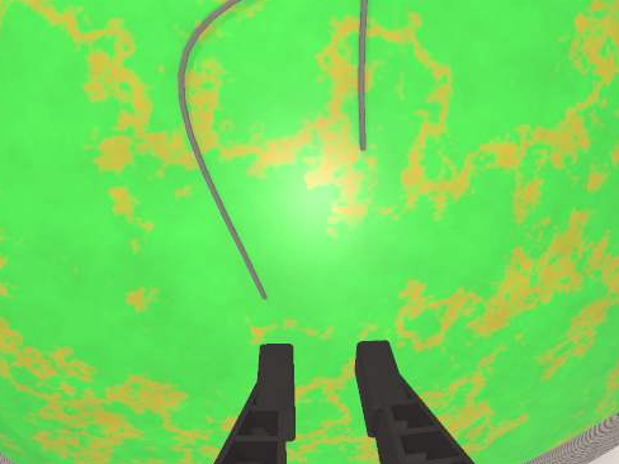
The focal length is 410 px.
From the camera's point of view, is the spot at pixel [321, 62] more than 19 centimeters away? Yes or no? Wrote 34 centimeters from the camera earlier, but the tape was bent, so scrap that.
Yes.
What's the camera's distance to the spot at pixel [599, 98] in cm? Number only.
27
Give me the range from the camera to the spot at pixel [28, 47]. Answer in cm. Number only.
19
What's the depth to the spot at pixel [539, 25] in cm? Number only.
23
